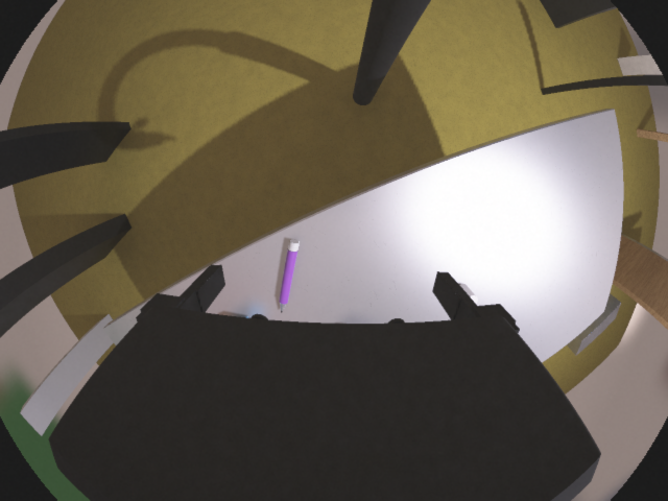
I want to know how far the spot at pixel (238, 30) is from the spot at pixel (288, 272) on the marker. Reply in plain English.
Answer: The 3D distance between the spot at pixel (288, 272) on the marker and the spot at pixel (238, 30) comes to 128.5 centimetres.
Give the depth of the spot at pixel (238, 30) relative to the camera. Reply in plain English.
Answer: The distance from the camera to the spot at pixel (238, 30) is 72.1 centimetres.
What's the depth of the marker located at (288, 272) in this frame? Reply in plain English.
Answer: The depth of the marker located at (288, 272) is 29.8 centimetres.
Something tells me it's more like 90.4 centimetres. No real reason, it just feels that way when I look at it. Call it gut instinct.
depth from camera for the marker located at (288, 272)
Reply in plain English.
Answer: The scene depth at the marker located at (288, 272) is 29.8 centimetres.
